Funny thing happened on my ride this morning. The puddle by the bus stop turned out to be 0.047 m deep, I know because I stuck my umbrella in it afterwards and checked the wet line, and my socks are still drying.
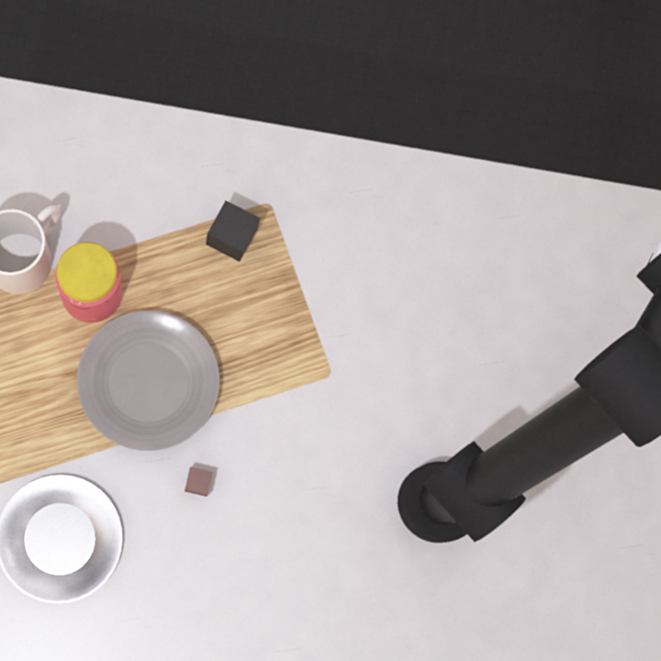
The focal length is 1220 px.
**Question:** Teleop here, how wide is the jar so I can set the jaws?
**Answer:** 0.07 m

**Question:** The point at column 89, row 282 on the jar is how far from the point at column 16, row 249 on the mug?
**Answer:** 0.16 m

